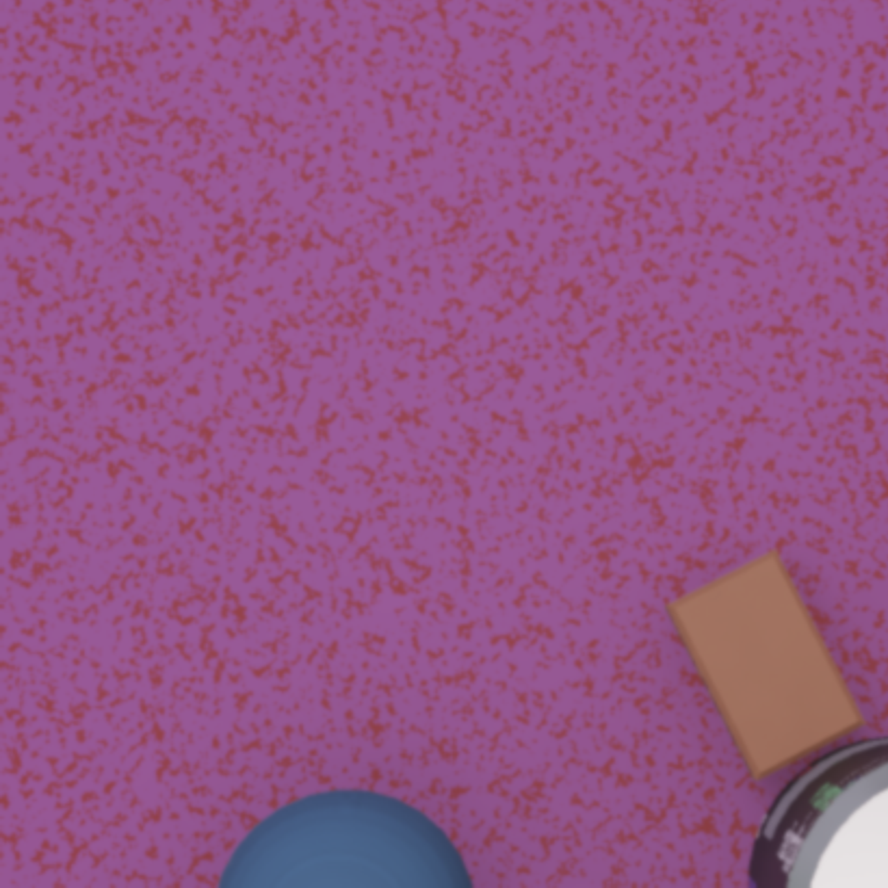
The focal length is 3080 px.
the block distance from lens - 26.7 inches
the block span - 1.7 inches
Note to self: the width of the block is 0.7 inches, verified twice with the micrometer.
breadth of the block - 0.7 inches
